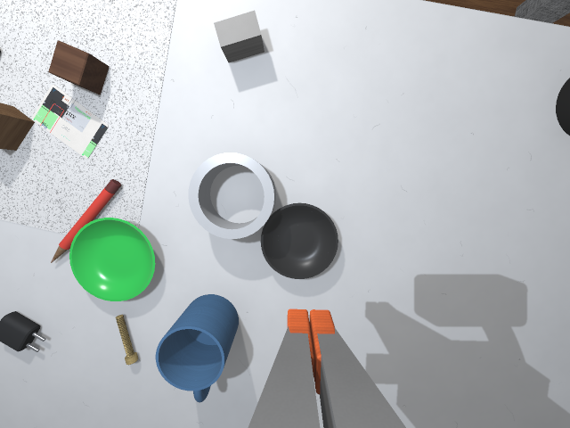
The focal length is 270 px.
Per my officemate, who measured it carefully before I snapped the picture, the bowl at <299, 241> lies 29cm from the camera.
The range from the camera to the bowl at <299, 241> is 29cm.
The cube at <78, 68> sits 24.6cm from the camera.
